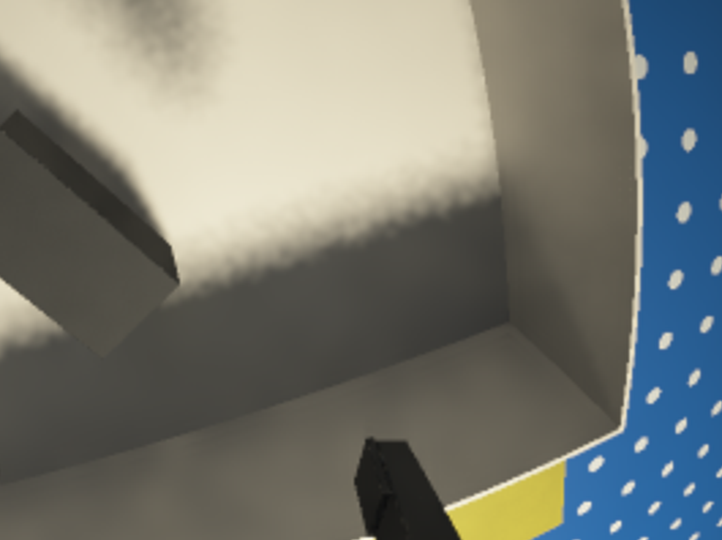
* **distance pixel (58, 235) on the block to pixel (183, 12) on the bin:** 3 inches
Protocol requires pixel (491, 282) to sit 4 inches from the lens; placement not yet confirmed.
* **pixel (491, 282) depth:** 10 inches
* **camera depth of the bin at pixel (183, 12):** 7 inches
